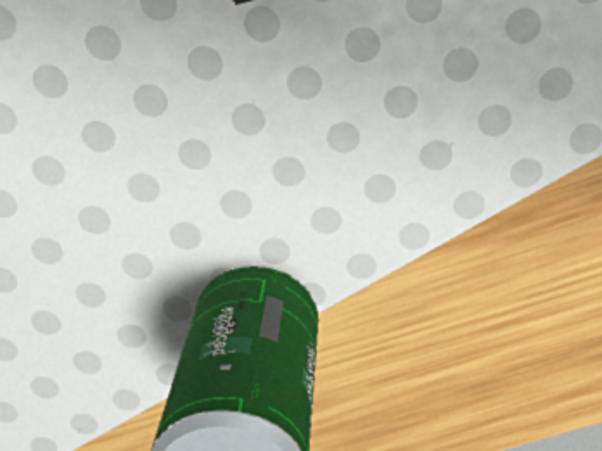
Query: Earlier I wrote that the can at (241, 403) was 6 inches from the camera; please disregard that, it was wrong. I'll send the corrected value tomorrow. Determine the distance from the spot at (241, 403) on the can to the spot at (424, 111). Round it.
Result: About 6 inches
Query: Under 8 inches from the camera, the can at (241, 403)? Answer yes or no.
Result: No
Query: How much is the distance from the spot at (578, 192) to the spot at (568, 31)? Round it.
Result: About 3 inches
